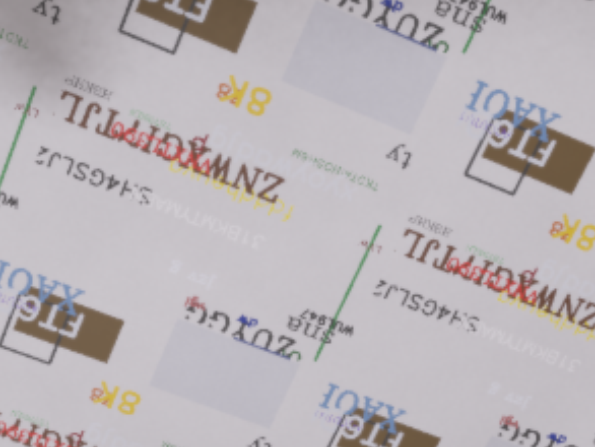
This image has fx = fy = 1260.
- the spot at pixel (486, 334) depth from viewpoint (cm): 20.6
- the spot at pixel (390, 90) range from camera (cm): 19.1
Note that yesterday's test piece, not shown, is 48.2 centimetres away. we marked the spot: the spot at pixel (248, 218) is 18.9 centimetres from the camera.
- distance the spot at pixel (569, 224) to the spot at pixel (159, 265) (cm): 6.2
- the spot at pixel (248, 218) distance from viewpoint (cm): 18.9
